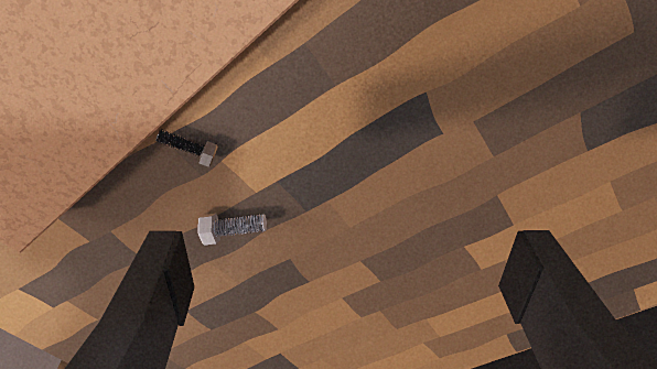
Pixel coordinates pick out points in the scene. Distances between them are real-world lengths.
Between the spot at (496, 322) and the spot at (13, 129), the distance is 24.9 cm.
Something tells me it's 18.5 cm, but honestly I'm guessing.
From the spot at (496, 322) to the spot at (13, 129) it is 24.9 cm.
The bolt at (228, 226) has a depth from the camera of 19.6 cm.
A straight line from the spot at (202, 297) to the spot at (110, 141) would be 11.8 cm long.
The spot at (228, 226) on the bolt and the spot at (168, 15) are 9.7 cm apart.
